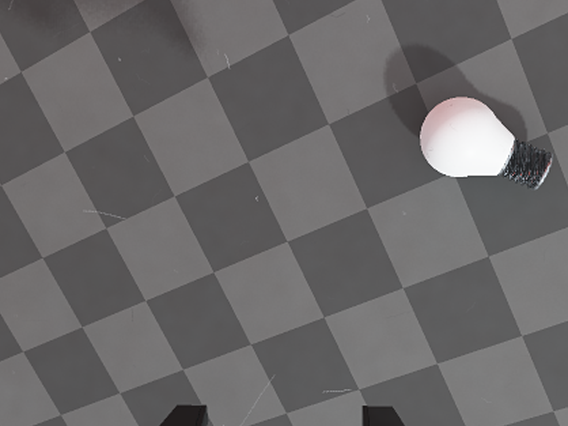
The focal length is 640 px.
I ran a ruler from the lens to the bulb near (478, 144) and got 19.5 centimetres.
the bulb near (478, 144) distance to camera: 19.5 centimetres
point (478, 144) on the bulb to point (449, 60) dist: 3.5 centimetres
